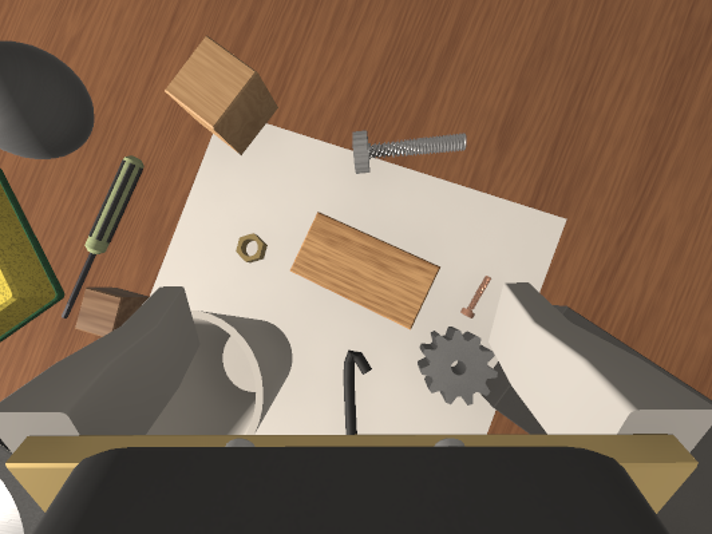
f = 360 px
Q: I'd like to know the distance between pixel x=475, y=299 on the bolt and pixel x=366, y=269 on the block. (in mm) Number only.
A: 67
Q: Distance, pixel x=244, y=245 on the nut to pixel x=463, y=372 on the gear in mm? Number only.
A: 148
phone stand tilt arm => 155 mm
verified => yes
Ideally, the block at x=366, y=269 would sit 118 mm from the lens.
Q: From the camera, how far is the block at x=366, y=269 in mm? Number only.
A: 190
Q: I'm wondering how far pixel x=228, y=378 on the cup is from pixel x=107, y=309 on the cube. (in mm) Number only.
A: 82
